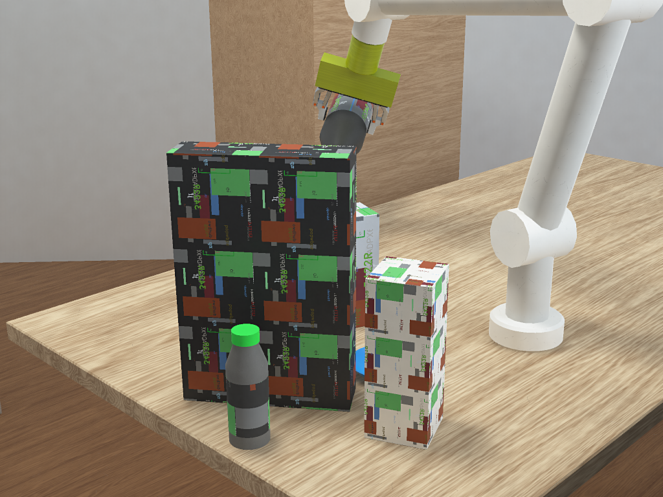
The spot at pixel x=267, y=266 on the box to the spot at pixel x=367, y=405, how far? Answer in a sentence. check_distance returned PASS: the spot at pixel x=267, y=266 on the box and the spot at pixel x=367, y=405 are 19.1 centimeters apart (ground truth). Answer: The straight-line distance between the spot at pixel x=267, y=266 on the box and the spot at pixel x=367, y=405 is 19.1 centimeters.
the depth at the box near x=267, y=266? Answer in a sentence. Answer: The distance between the lens and the box near x=267, y=266 is 100.4 centimeters.
